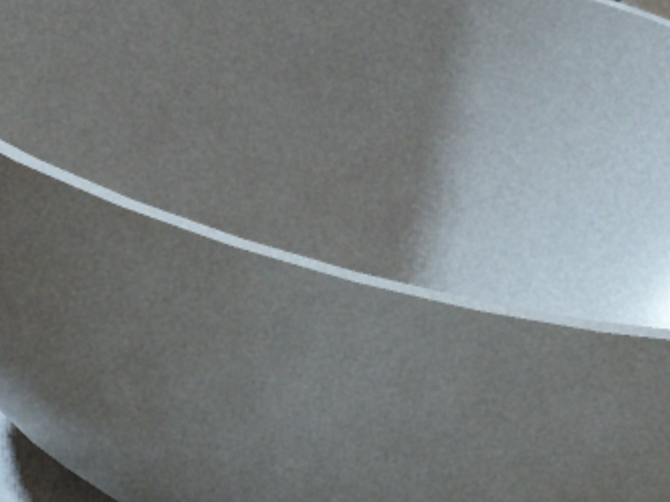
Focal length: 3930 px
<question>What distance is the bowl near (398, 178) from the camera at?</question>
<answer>50.9cm</answer>
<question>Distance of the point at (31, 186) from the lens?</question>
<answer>39.1cm</answer>
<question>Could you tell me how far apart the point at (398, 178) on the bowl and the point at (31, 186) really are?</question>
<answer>12.4cm</answer>
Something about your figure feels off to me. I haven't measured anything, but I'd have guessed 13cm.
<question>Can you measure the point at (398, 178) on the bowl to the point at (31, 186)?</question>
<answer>12.4cm</answer>
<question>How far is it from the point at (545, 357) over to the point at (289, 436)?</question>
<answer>2.8cm</answer>
